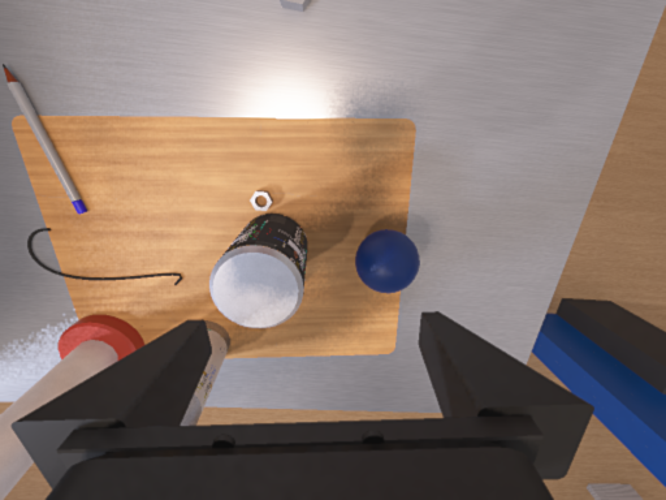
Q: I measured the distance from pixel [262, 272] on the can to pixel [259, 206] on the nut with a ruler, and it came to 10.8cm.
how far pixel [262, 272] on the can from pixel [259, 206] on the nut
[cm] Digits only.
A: 10.8
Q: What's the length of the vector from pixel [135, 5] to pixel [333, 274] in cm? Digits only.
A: 30.7
